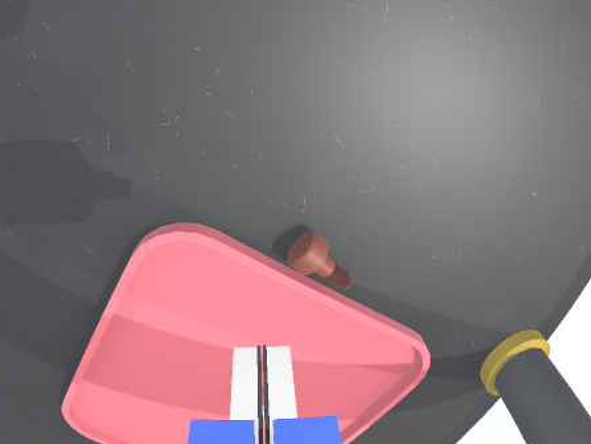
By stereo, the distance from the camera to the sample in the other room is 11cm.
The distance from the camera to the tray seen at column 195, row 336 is 34.2cm.
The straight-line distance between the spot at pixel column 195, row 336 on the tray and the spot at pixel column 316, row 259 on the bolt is 13.8cm.
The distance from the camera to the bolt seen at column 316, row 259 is 28.9cm.
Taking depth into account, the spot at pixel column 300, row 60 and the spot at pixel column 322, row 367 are 27.6cm apart.
